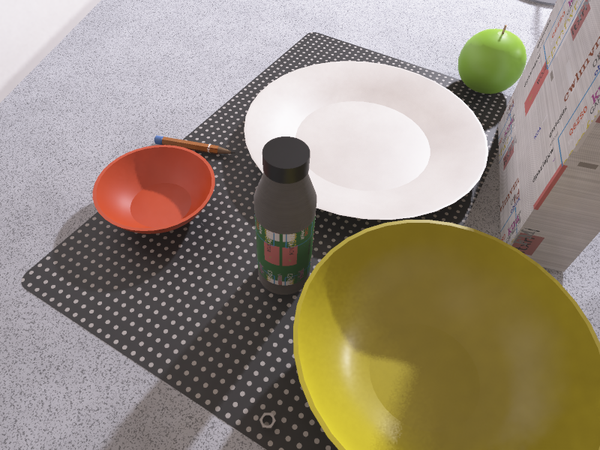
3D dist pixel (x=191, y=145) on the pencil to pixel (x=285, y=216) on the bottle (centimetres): 21.9
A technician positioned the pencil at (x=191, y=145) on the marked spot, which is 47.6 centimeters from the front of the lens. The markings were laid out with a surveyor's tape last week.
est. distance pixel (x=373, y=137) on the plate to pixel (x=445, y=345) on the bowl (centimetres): 24.5
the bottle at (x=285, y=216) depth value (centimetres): 29.9
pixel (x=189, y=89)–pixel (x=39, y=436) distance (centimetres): 39.7
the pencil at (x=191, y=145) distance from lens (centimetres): 47.6
